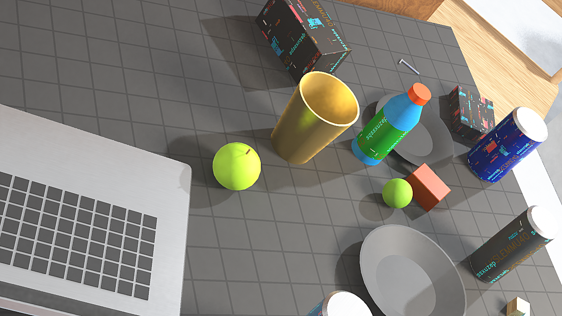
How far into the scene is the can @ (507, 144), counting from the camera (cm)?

about 135 cm

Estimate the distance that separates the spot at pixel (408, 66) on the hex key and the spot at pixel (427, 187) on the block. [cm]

about 29 cm

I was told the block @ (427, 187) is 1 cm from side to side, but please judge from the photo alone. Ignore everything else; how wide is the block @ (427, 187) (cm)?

about 6 cm

